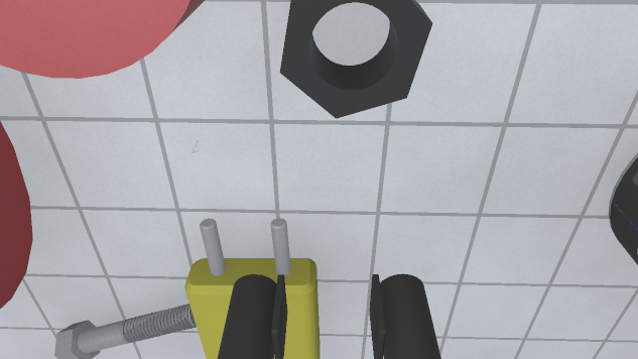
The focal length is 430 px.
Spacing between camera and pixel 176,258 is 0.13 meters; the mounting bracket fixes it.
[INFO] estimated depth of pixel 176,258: 0.13 meters
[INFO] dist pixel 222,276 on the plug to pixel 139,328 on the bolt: 0.04 meters
